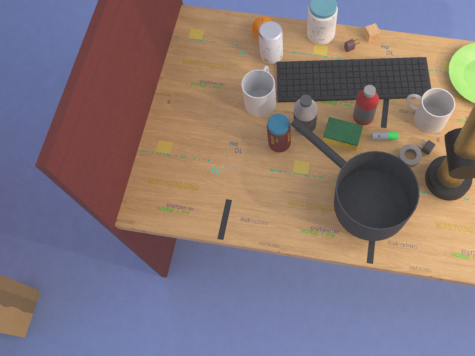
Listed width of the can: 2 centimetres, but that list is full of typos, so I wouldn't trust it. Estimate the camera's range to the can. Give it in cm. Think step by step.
True span ≈ 6.3 cm
Opposite edges: (259, 43), (282, 41)
Span in the image = √((282 − 259)² + (43 − 41)²) = 23 px
Focal length ≈ 550 px
Distance = focal length × true span ÷ span in the image = 550 × 6.3 ÷ 23 = 150.7 cm
